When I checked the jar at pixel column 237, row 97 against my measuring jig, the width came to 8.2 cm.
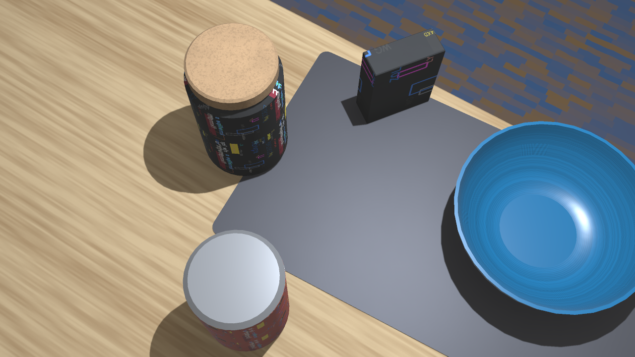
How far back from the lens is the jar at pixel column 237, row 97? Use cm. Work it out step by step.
Physical span: about 8.2 cm (given)
Edge pixels: (193, 114), (283, 84)
Span in the image = sqrt((283 - 193)^2 + (114 - 84)^2) = 95 px
Focal length: about 650 px
Distance from the camera = focal length * physical span / span in the image = 650 * 8.2 / 95 = 56.1 cm
